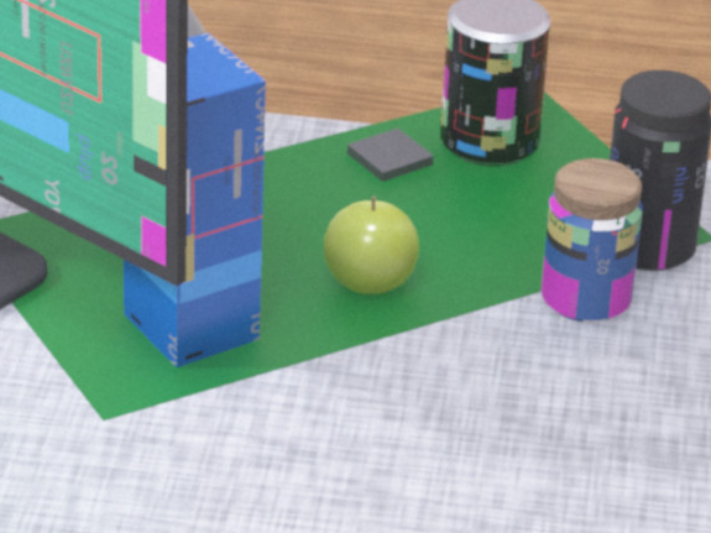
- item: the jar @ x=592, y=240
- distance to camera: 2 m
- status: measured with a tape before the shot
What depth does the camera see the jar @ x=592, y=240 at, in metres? 2 m.
